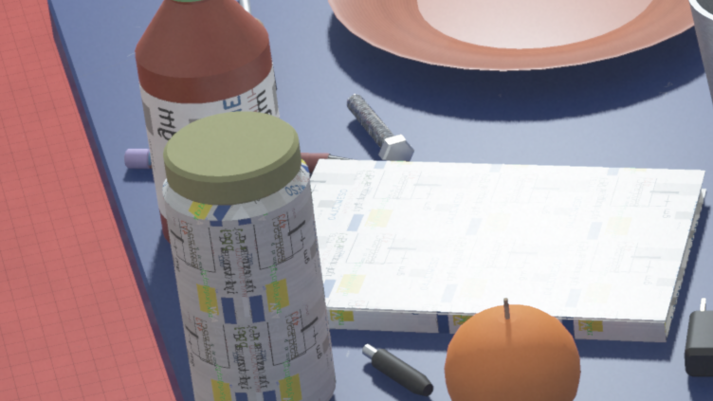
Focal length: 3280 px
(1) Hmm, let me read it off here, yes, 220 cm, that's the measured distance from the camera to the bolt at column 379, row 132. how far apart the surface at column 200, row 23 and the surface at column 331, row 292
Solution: Roughly 19 cm
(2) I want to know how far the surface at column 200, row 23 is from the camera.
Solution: Roughly 205 cm
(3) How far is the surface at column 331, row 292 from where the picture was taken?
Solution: Roughly 204 cm
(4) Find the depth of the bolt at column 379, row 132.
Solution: 220 cm
